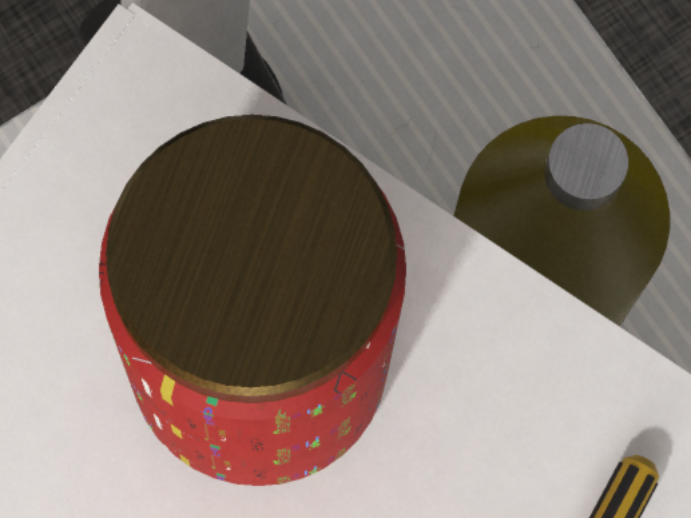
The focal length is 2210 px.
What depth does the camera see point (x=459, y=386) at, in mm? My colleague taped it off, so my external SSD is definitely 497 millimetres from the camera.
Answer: Roughly 765 millimetres from the viewpoint.
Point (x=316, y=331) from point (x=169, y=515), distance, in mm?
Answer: Around 162 millimetres.
